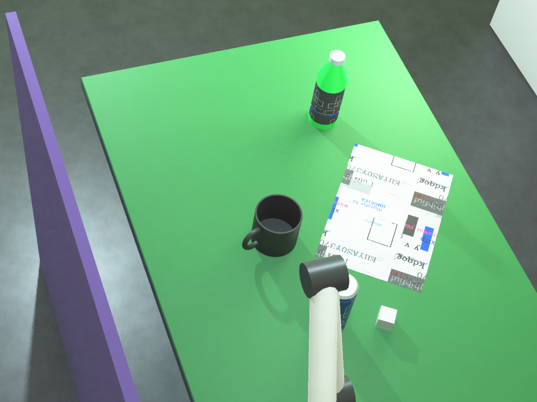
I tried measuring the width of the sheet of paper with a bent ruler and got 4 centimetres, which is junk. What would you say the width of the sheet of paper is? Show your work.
Depth: about 195.3 cm
Edges: (334, 200), (437, 234)
Size in the image = sqrt((437 - 334)^2 + (234 - 200)^2) = 108 px
Focal length: about 1000 px
Real size = depth * size in the image / focal length = 195.3 * 108 / 1000 = 21.1 cm
